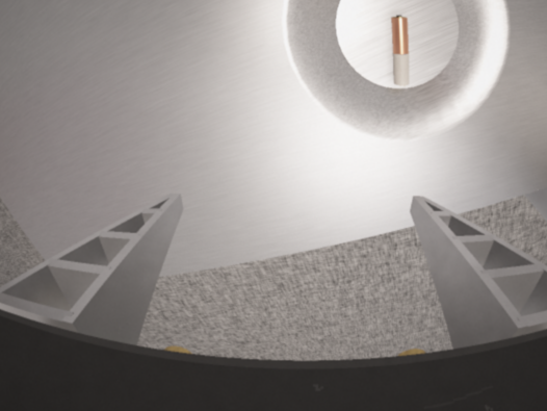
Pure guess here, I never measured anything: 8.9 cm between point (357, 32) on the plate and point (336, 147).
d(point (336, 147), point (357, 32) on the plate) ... 8.3 cm
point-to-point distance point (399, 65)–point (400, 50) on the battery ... 0.9 cm
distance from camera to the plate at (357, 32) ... 17.7 cm
